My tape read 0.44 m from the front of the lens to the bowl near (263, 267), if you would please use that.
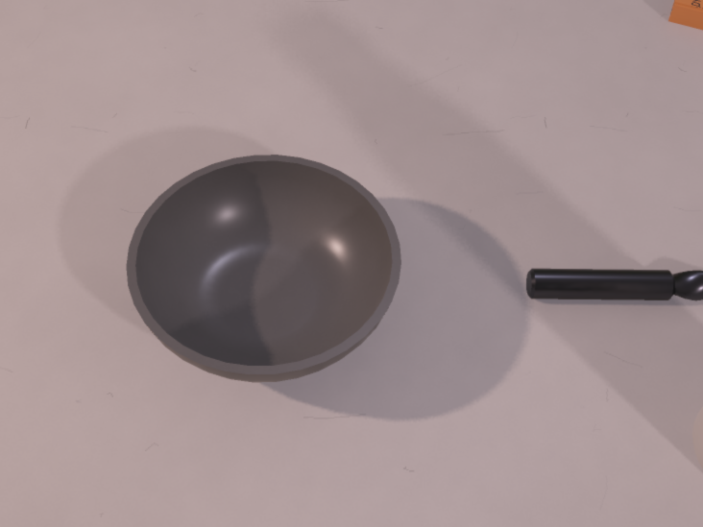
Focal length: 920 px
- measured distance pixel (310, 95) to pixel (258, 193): 0.097 m
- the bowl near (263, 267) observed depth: 0.44 m
